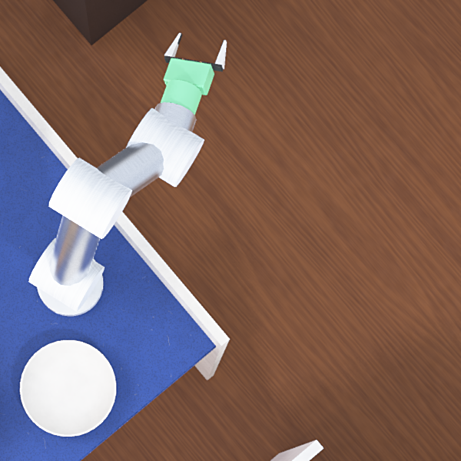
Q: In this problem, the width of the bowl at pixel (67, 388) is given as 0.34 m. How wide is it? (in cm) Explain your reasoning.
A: True size = 34.0 cm, as given
No estimate is needed, so the answer is 34.0 cm.
